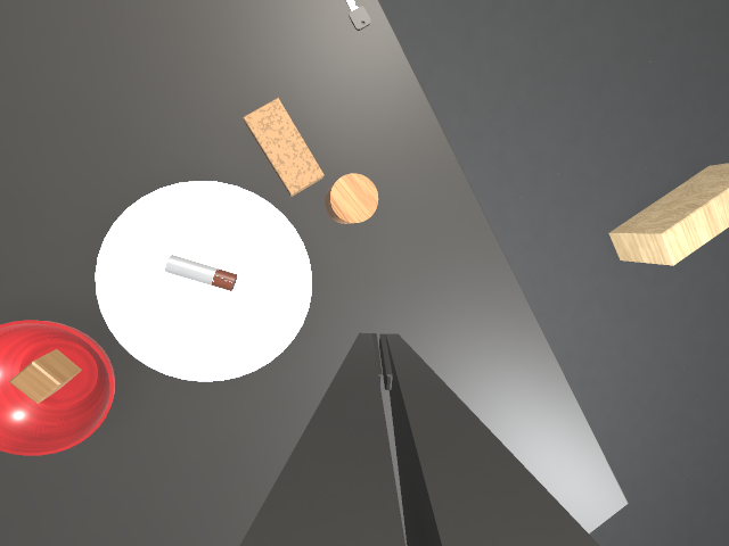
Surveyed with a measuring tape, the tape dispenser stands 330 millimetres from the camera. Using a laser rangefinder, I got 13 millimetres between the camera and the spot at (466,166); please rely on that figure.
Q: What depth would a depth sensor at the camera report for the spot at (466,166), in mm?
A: It looks closer to 1360 millimetres, so I'd double-check that 13 millimetres.
